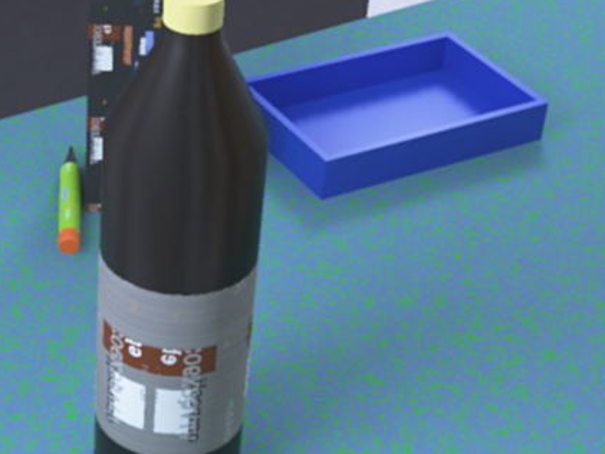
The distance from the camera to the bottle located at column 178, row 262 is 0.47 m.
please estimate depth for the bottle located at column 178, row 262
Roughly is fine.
0.47 m

